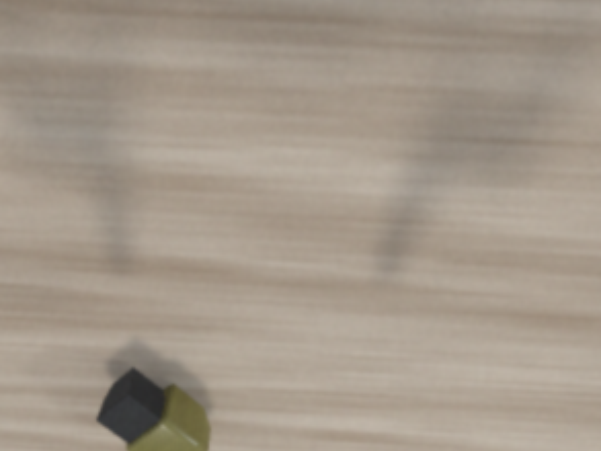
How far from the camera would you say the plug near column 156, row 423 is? 156 mm
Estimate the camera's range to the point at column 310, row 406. 177 mm
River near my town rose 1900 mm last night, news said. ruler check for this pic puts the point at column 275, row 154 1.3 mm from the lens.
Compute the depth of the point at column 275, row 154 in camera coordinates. 1.3 mm can't be right. It looks like about 143 mm.
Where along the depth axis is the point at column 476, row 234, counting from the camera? 155 mm
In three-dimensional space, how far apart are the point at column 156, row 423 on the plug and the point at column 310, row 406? 49 mm
